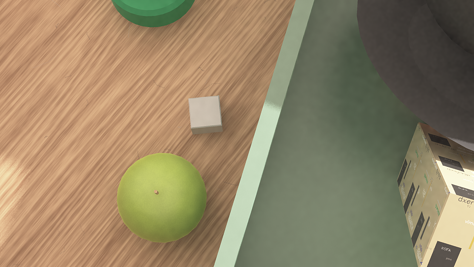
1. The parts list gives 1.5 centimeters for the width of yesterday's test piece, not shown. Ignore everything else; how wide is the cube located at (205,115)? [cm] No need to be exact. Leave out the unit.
3
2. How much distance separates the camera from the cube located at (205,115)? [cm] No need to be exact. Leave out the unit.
56
